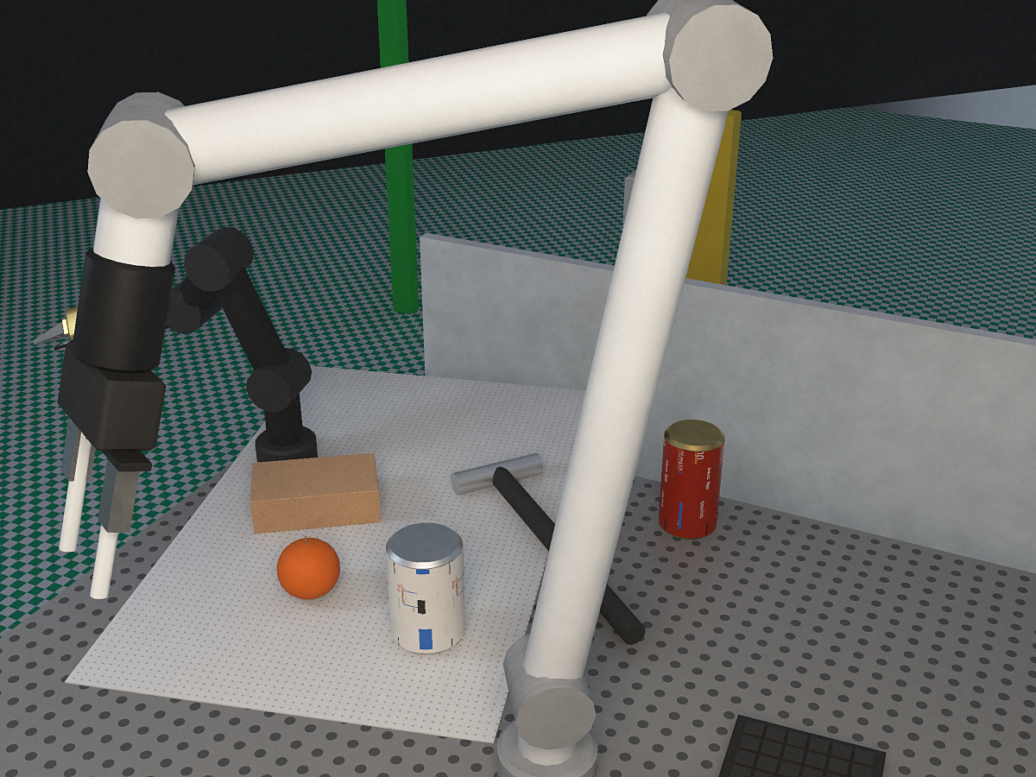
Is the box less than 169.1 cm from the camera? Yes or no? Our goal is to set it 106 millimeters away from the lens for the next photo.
Yes.
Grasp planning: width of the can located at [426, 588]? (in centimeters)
7.2 cm.
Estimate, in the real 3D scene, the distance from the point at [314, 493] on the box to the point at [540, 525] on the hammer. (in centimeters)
25.6 cm.
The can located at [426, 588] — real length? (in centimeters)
12.6 cm.
